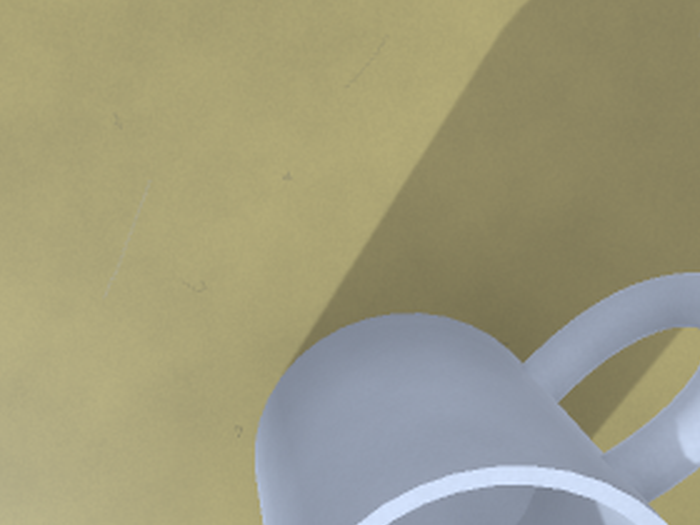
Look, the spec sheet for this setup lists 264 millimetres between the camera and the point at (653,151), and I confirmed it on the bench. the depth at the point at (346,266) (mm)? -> The camera sees the point at (346,266) at a depth of 260 millimetres.
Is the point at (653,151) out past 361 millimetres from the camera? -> no
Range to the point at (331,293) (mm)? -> The point at (331,293) has a depth from the camera of 261 millimetres.
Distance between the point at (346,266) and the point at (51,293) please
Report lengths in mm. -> A string stretched from the point at (346,266) to the point at (51,293) would measure 70 millimetres.
